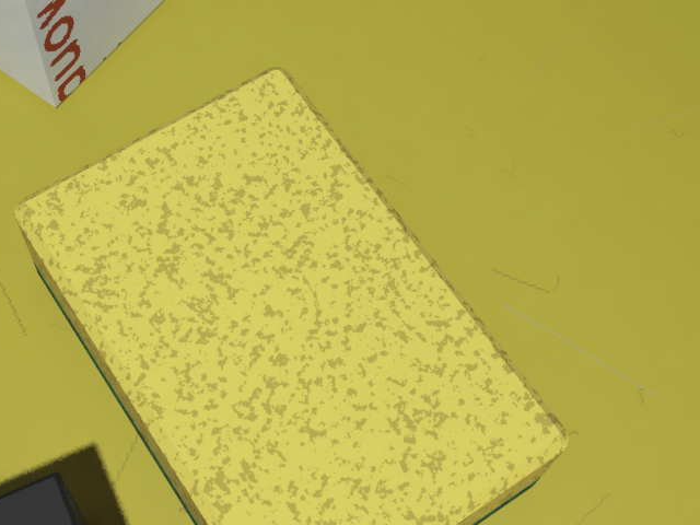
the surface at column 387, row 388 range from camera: 203 millimeters.
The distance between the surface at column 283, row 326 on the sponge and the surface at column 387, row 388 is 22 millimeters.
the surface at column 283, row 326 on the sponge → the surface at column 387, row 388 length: 22 millimeters.
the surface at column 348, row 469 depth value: 202 millimeters.
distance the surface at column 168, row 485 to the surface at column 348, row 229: 61 millimeters.
